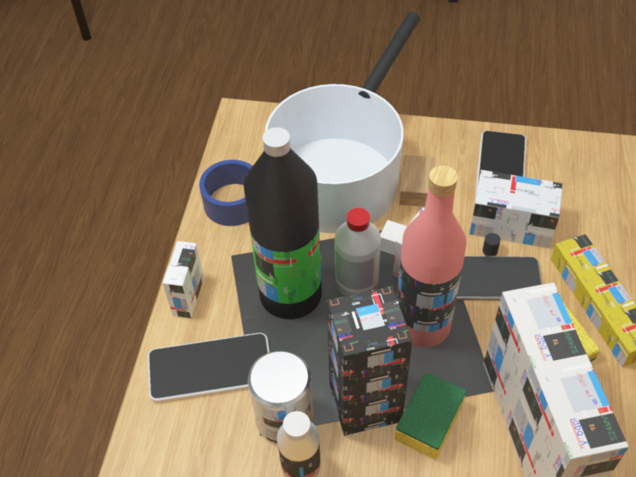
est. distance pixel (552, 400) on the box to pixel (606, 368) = 0.25 metres
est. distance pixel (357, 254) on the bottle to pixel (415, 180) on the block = 0.224 metres
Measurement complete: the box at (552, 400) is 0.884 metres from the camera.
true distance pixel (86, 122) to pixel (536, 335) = 1.862 metres
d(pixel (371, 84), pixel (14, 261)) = 1.291 metres
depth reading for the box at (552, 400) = 0.884 metres
